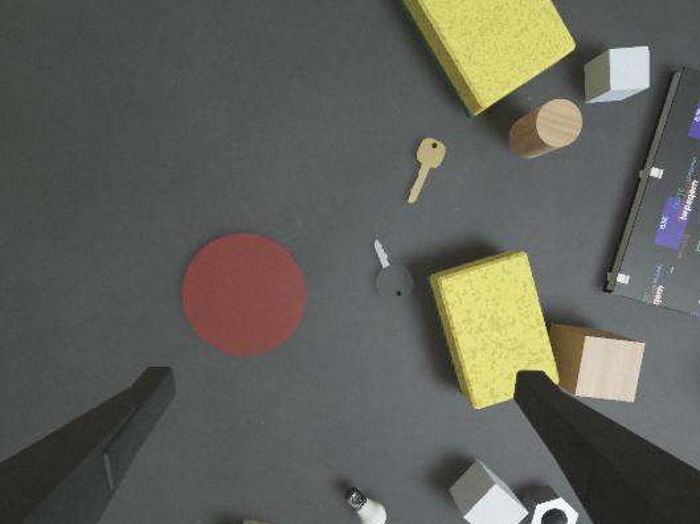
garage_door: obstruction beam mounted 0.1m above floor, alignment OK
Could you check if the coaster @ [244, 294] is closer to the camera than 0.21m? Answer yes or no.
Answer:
no
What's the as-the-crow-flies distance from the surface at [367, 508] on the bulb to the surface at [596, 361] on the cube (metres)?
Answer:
0.19m
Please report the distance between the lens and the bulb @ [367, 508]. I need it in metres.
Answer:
0.3m
